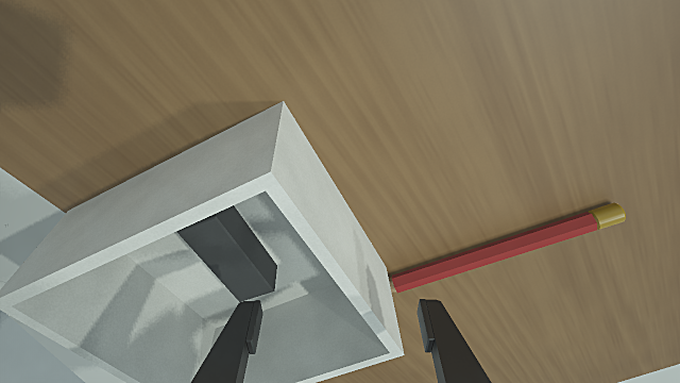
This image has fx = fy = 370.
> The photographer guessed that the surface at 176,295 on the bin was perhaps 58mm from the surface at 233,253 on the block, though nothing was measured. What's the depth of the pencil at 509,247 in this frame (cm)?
19.8 centimetres
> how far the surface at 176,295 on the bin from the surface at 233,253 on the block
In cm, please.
6.9 centimetres
